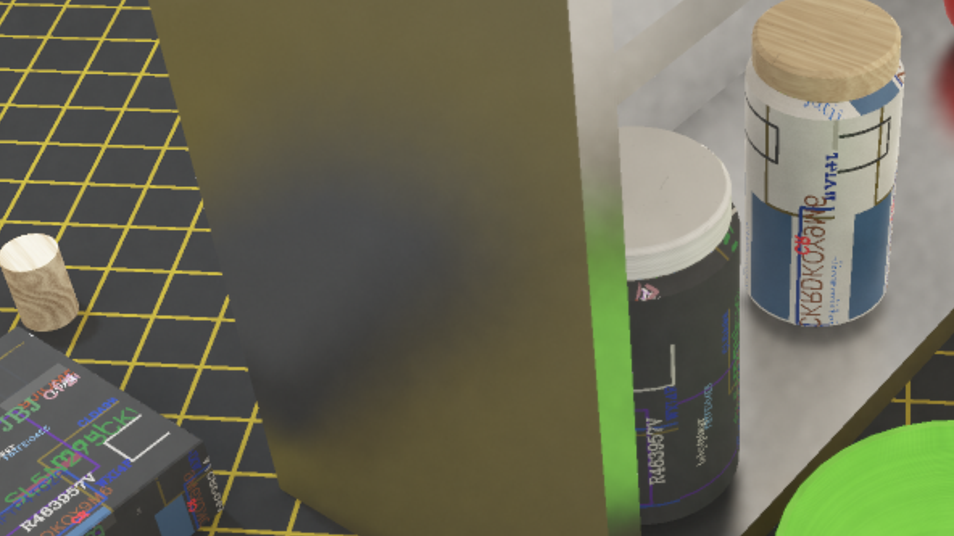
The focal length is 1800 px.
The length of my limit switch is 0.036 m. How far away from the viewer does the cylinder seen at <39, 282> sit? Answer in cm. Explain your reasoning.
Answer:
Real span ≈ 4.4 cm
Edges: (22, 237), (54, 328)
Apparent span = sqrt((54 - 22)^2 + (328 - 237)^2) = 96 px
Depth = focal length * real span / apparent span = 1800 * 4.4 / 96 = 82.5 cm
